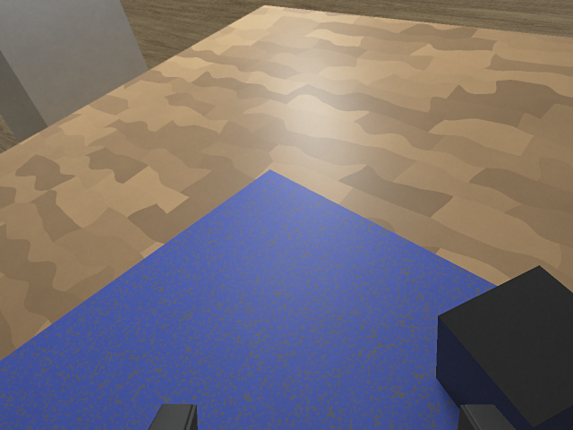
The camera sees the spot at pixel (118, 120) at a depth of 41.1 cm.
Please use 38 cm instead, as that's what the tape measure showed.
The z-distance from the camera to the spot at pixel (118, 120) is 38 cm.
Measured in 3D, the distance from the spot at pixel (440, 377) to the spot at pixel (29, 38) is 116.9 cm.
